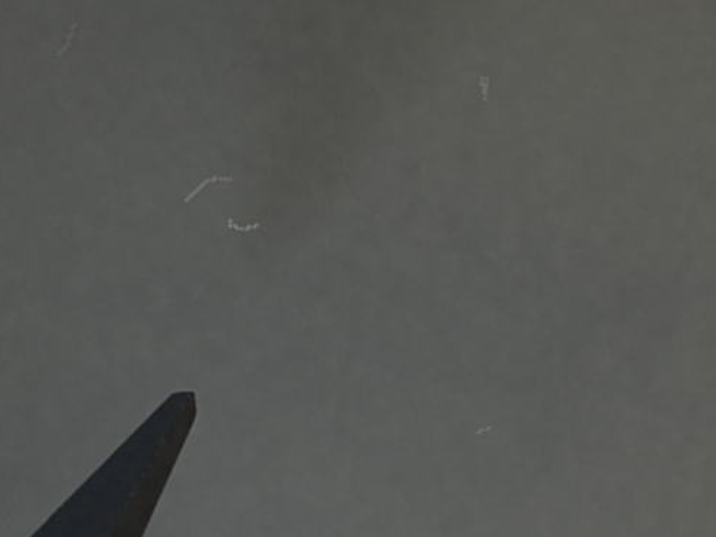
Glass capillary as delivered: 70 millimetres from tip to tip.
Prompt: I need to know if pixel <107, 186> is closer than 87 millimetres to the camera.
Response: No.

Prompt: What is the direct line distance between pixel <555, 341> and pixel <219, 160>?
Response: 72 millimetres.

